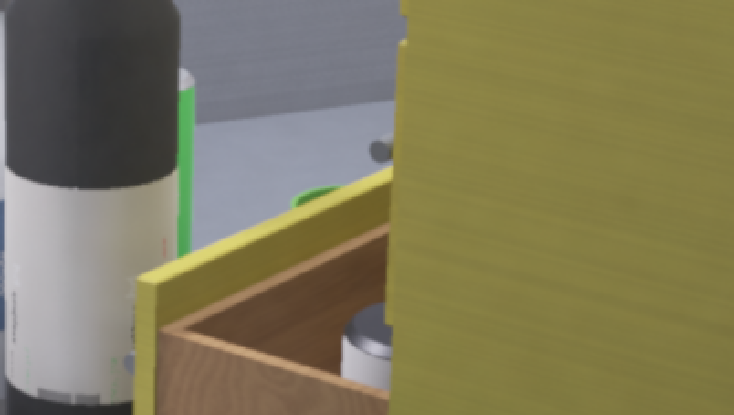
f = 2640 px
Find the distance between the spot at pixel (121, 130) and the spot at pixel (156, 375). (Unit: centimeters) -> Roughly 13 centimeters.
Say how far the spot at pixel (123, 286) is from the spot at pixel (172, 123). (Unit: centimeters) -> Roughly 9 centimeters.
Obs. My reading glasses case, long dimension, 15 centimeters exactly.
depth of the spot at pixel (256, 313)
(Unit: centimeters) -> Roughly 129 centimeters.
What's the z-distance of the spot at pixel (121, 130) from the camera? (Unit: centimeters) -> Roughly 129 centimeters.
